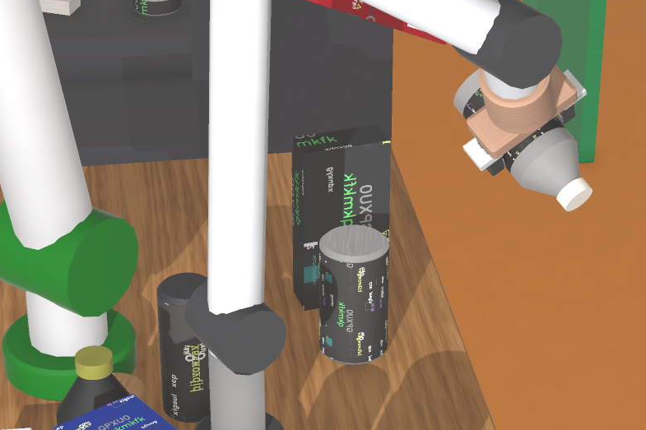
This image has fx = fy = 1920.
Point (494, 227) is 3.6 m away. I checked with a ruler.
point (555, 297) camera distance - 3.4 m
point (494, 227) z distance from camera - 3.6 m
